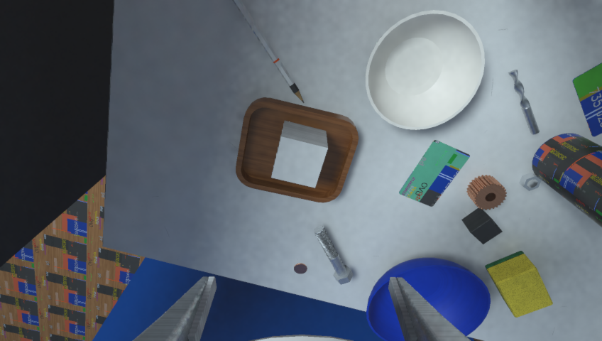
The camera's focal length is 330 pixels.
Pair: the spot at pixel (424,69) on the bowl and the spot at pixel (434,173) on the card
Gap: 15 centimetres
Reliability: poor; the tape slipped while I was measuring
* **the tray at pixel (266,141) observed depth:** 41 centimetres
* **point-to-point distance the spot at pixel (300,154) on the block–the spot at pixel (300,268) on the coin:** 23 centimetres
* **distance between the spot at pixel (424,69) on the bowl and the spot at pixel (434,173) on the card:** 14 centimetres
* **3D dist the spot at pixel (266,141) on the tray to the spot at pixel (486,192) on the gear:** 28 centimetres
